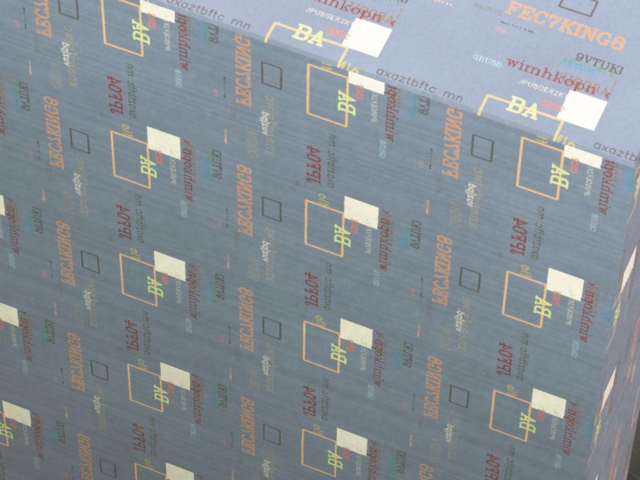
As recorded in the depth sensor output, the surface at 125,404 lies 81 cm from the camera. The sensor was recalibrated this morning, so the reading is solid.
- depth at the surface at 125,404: 81 cm
